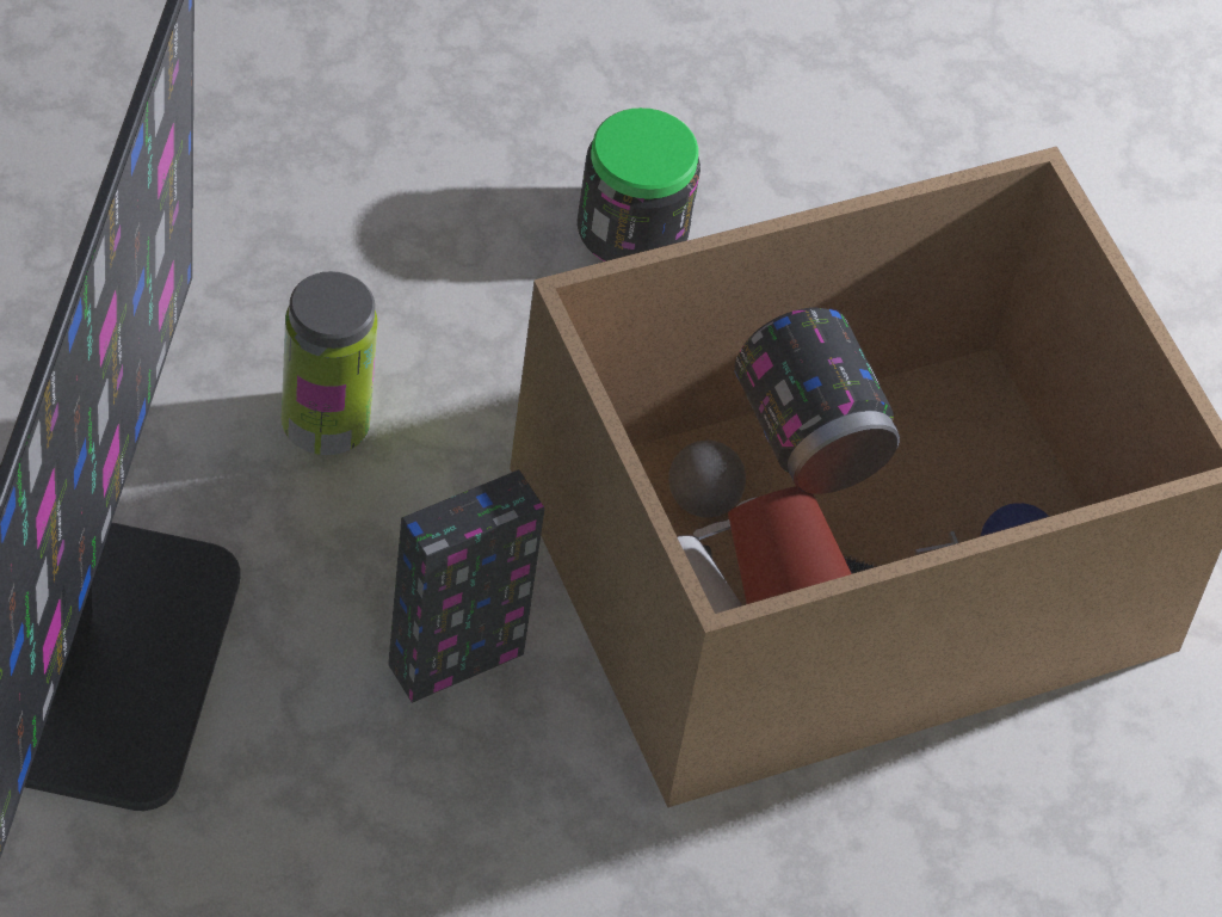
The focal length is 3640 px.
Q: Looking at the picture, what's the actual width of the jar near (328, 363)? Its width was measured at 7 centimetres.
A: 7 centimetres
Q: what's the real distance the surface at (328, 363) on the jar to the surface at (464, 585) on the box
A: approximately 24 centimetres
